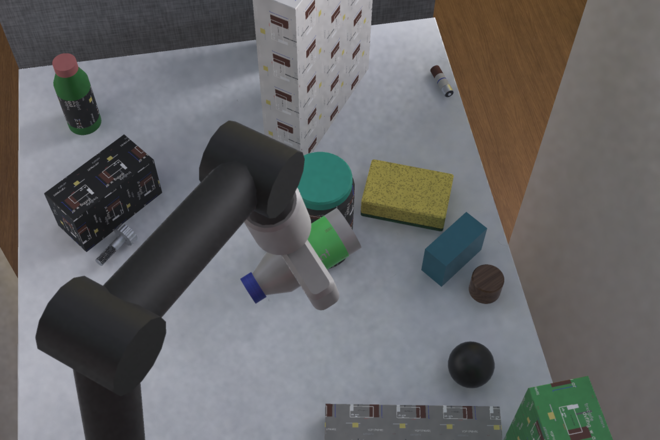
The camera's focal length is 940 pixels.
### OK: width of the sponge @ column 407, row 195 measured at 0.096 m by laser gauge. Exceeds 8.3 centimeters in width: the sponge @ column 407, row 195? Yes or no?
yes

